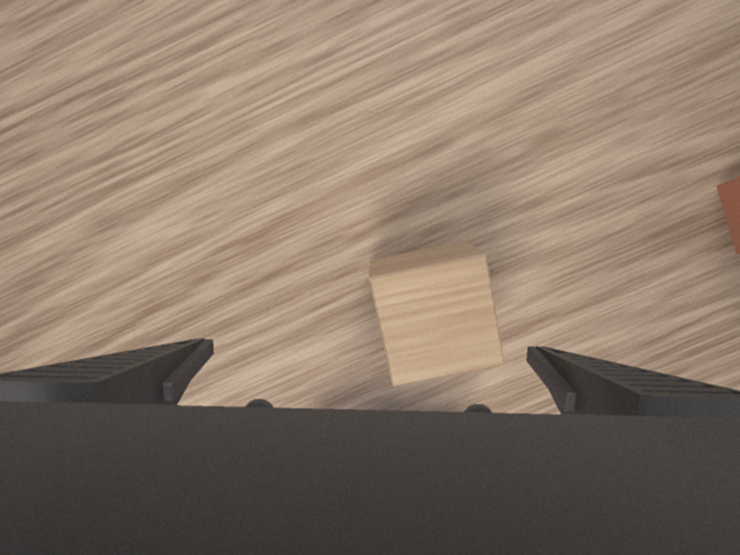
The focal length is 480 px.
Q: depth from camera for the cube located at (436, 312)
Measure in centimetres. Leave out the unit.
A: 21
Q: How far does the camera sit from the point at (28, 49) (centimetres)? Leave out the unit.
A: 24
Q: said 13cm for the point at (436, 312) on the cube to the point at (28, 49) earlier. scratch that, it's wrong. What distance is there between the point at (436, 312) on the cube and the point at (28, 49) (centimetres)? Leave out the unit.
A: 24
